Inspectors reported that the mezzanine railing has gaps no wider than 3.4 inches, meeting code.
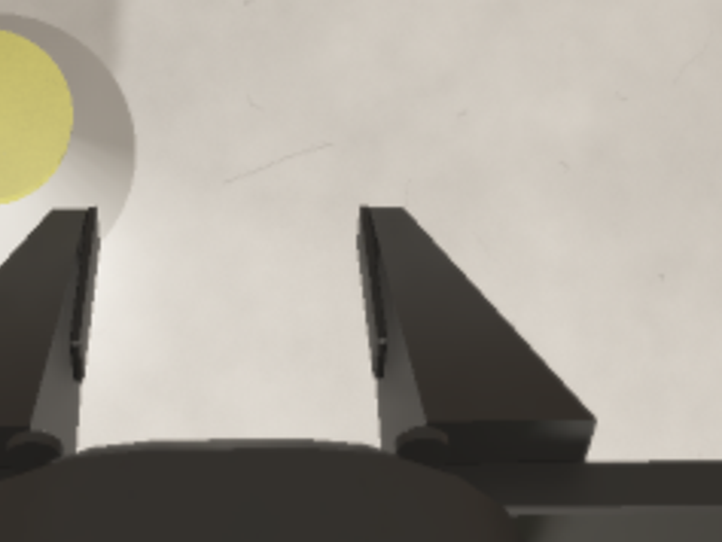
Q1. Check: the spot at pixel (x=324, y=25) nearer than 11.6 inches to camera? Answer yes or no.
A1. no

